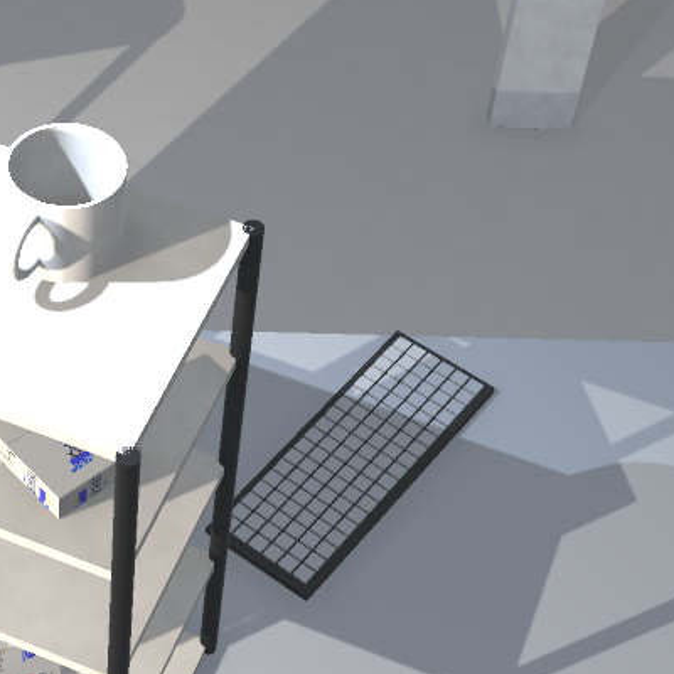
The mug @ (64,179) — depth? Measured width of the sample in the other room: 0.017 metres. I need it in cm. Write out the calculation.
Actual size ≈ 8.8 cm
Endpoints: (5, 203), (125, 203)
Apparent size = 125 - 5 = 120 px
Focal length ≈ 1940 px
Depth = focal length · actual size / apparent size = 1940 · 8.8 / 120 = 142.3 cm
